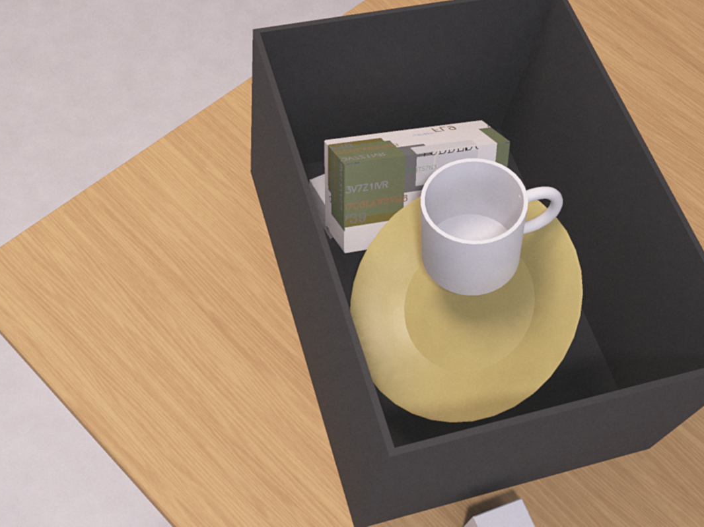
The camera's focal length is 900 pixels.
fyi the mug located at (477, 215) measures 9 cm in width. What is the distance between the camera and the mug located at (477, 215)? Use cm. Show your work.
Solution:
Actual size = 9.0 cm, as given
Endpoints: (420, 203), (520, 248)
Apparent size = sqrt((520 - 420)^2 + (248 - 203)^2) = 110 px
Depth = focal length * actual size / apparent size = 900 * 9.0 / 110 = 73.6 cm
